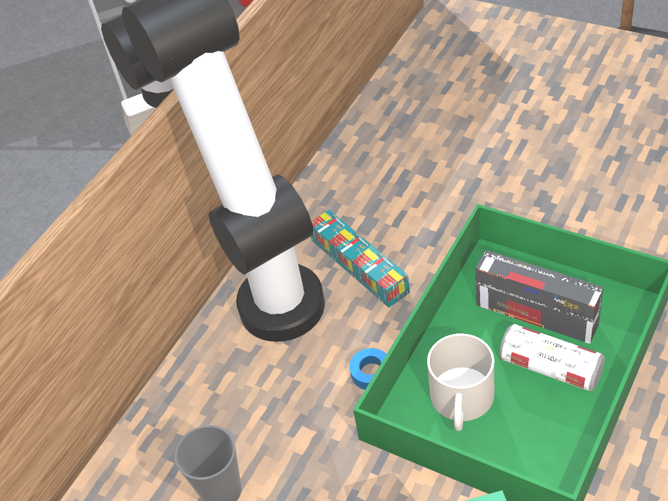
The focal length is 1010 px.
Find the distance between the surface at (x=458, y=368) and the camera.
1.4 meters
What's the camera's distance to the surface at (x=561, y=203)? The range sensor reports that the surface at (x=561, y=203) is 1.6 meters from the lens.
1.6 meters
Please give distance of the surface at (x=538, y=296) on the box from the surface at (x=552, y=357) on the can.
0.1 meters
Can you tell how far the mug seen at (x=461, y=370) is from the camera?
1.4 meters
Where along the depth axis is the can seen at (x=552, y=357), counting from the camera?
1.4 meters
